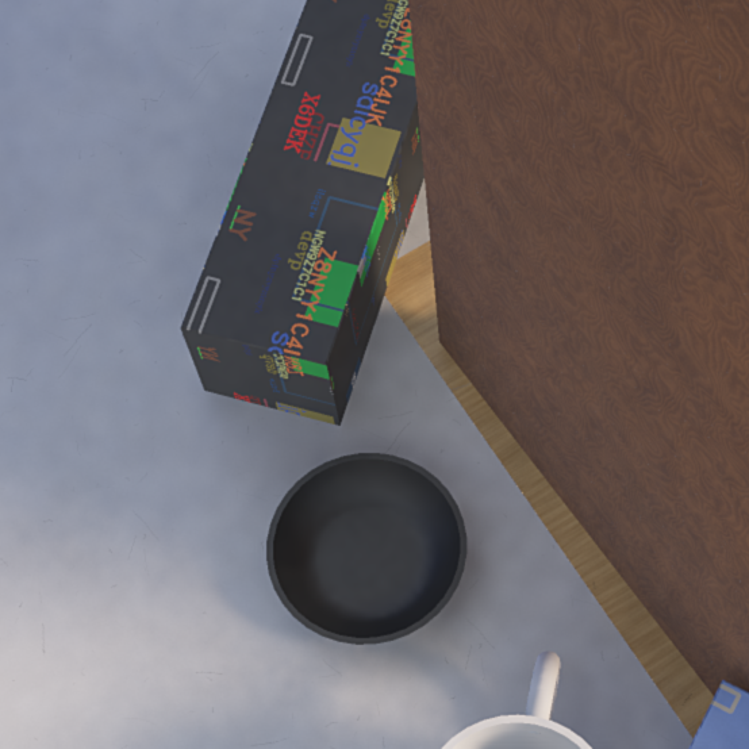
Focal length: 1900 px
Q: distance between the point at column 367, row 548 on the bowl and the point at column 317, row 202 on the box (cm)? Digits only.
15.9
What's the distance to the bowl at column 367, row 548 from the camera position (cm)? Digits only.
86.7
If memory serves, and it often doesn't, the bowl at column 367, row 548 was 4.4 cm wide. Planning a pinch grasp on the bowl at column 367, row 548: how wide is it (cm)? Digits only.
8.9
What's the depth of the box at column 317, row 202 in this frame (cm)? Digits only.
86.3
